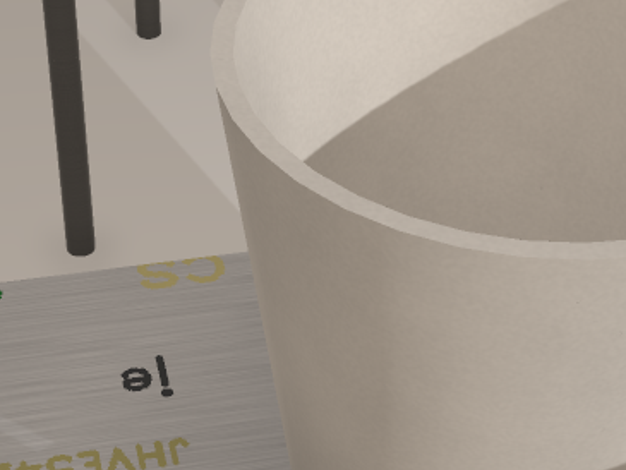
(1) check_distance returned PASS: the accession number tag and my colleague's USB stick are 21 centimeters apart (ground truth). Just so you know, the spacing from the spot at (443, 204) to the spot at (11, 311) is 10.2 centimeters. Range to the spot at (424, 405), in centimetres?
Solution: 26.2 centimeters.
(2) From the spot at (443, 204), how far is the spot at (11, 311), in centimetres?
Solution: From what you told me, 10.2 centimeters.
